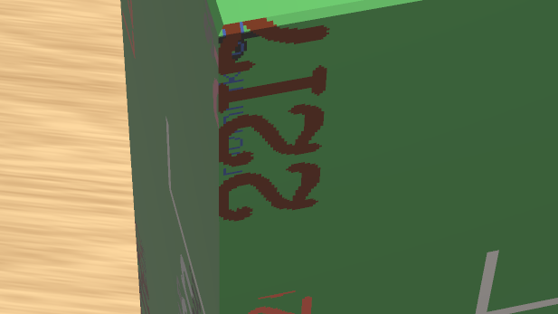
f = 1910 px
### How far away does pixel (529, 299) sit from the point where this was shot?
26.9 cm.

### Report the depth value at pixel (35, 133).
43.4 cm.

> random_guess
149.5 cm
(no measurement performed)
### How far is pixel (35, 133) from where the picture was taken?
43.4 cm.

